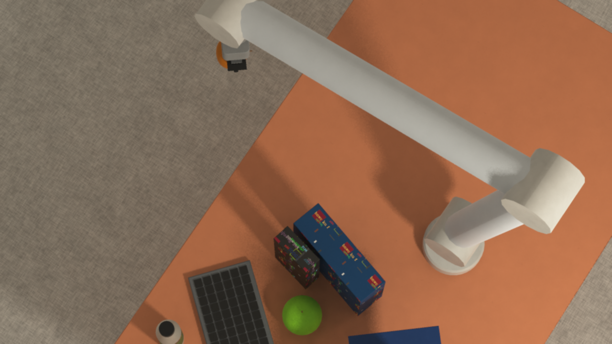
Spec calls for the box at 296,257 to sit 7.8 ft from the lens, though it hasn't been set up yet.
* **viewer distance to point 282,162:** 10.9 ft
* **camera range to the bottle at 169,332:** 10.1 ft
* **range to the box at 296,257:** 10.1 ft
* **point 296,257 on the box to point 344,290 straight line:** 0.4 ft
